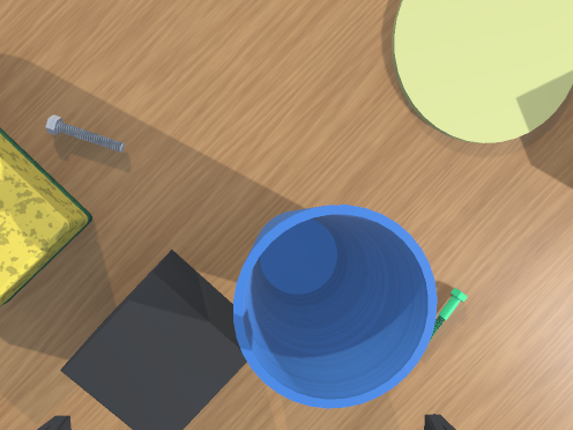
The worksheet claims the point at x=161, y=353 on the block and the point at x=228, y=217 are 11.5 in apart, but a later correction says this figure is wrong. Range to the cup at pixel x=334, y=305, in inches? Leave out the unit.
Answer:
8.1
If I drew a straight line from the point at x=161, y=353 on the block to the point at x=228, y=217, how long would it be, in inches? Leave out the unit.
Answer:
3
